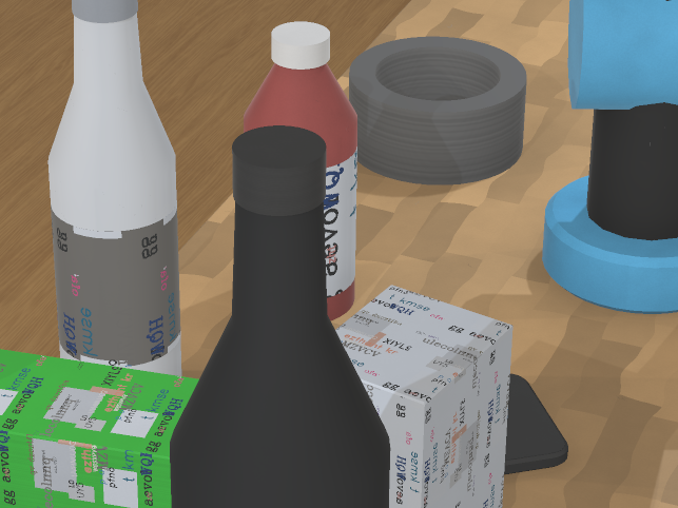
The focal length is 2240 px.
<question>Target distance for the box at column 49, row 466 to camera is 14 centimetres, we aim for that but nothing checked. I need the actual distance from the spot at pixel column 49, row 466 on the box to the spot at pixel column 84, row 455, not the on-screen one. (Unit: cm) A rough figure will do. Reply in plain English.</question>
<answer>The spot at pixel column 49, row 466 on the box and the spot at pixel column 84, row 455 are 2 centimetres apart.</answer>
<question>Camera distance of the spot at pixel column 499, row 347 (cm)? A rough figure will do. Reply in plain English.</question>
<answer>The depth of the spot at pixel column 499, row 347 is 95 centimetres.</answer>
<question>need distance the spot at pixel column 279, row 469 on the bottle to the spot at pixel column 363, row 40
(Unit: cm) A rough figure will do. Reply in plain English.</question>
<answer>Measured point to point, the spot at pixel column 279, row 469 on the bottle and the spot at pixel column 363, row 40 are 267 centimetres apart.</answer>
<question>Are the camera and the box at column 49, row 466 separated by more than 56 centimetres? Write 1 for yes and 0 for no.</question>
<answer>1</answer>
